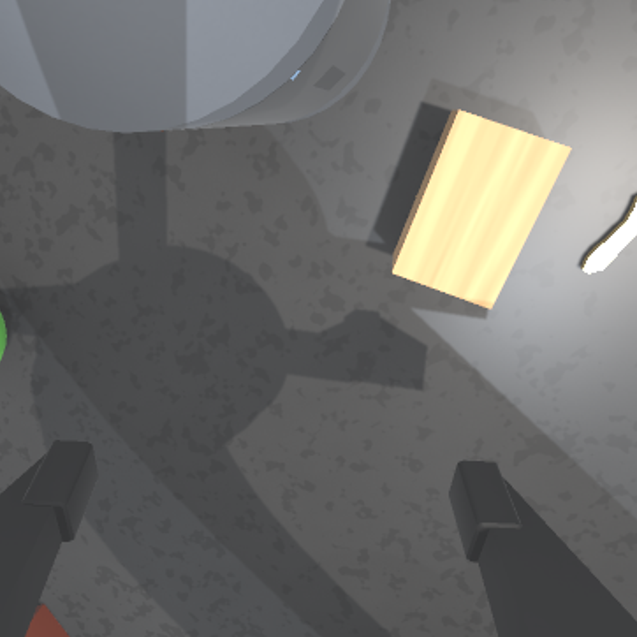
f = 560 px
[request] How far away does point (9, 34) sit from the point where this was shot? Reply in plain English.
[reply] It's roughly 61 mm from the lens.
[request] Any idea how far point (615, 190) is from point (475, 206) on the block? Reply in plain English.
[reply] 45 mm or so.
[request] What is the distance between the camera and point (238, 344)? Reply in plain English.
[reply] About 190 mm.
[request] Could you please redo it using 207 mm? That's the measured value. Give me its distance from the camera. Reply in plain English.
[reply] 207 mm, as you mentioned.
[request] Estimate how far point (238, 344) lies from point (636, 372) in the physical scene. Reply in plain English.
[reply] 135 mm
